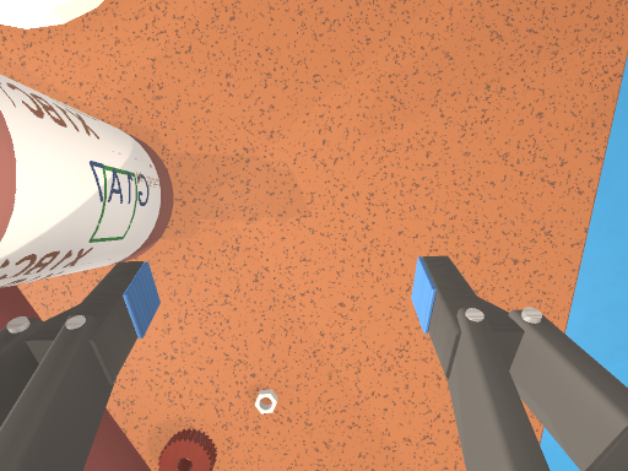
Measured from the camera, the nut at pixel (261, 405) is 0.184 m away.
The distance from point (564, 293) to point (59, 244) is 0.214 m.
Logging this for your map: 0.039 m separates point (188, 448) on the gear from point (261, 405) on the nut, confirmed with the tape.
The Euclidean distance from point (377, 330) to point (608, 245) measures 1.079 m.
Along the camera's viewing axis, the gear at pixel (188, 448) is 0.176 m out.
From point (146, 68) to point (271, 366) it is 0.157 m.
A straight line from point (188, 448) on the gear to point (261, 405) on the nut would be 0.039 m long.
